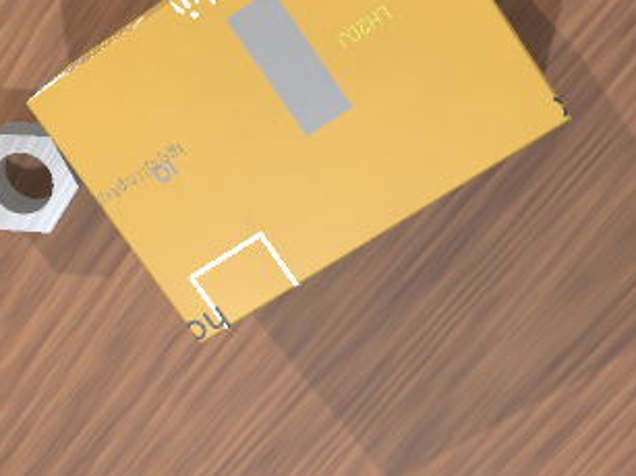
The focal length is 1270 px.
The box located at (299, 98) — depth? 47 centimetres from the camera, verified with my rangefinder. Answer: The camera is 47 centimetres from the box located at (299, 98).
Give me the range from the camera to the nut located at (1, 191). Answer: The camera is 55.2 centimetres from the nut located at (1, 191).
